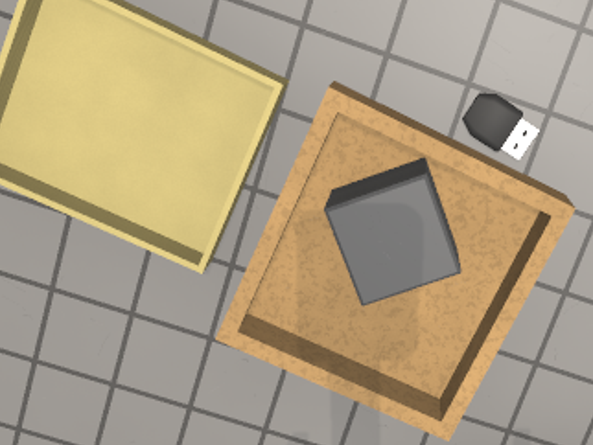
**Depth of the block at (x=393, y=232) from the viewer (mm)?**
354 millimetres

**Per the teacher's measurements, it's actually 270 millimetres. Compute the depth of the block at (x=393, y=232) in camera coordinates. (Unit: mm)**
270 millimetres

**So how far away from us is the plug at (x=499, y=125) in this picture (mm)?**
286 millimetres

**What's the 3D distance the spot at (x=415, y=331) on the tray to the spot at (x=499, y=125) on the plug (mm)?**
71 millimetres

